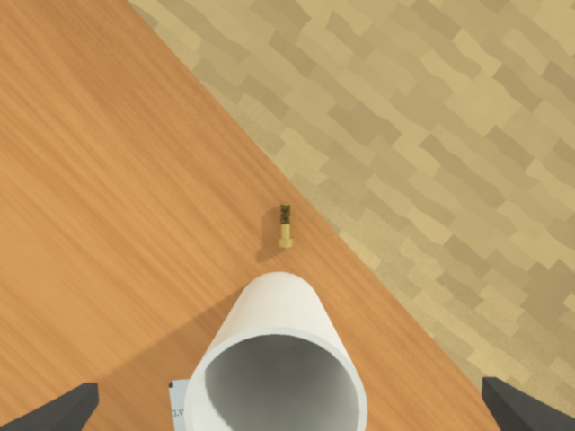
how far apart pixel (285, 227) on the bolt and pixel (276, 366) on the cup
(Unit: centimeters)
7.8 cm.

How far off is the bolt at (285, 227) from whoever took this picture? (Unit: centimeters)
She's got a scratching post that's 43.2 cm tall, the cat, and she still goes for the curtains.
29.8 cm.

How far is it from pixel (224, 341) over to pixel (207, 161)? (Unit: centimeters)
12.7 cm.

